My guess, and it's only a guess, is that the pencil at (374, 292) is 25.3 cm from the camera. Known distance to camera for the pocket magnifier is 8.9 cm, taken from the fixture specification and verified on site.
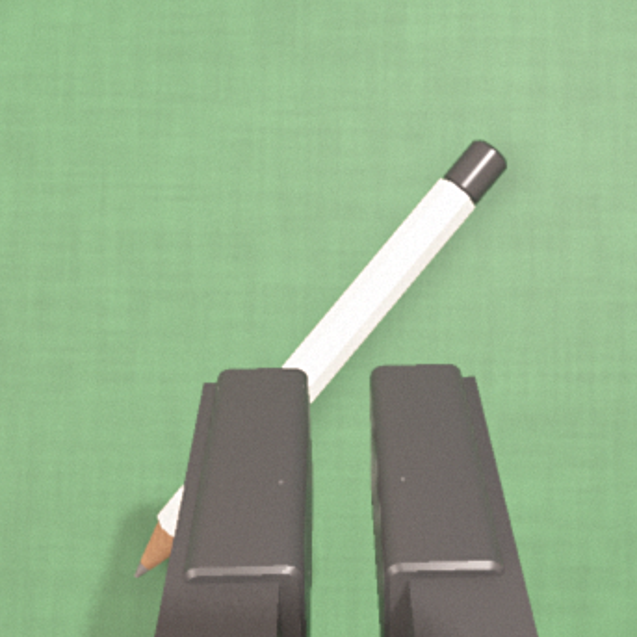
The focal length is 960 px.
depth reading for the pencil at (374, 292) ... 20.7 cm.
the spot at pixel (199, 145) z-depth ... 21.9 cm.
